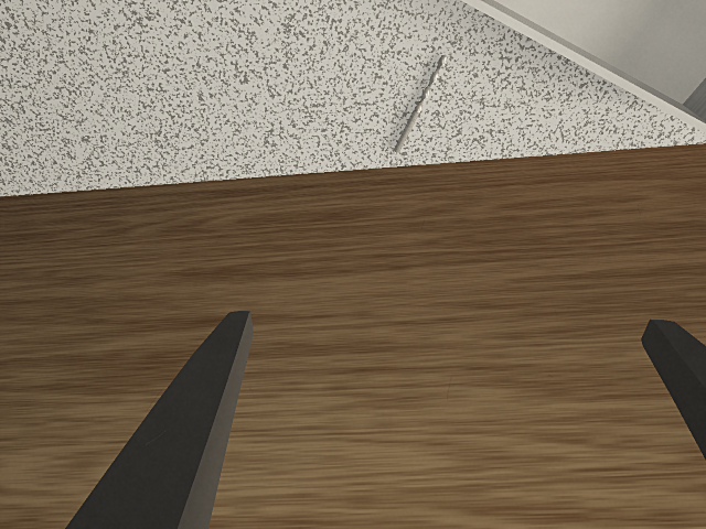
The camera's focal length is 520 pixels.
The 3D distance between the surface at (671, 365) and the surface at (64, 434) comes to 64.8 cm.
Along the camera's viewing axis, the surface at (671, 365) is 11.4 cm out.
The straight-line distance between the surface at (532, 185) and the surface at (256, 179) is 54 cm.
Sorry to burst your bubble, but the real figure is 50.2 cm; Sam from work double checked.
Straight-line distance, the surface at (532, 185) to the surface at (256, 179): 50.2 cm.
